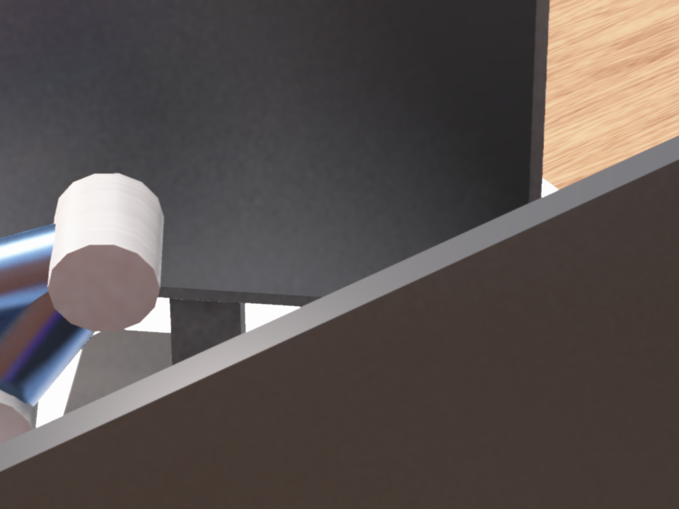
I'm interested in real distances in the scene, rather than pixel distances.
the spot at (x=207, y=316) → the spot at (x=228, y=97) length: 21 centimeters.
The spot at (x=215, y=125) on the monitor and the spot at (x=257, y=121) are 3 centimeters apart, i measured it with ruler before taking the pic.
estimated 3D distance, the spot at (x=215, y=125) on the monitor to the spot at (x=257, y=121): 3 centimeters.
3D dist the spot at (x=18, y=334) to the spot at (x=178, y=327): 27 centimeters.
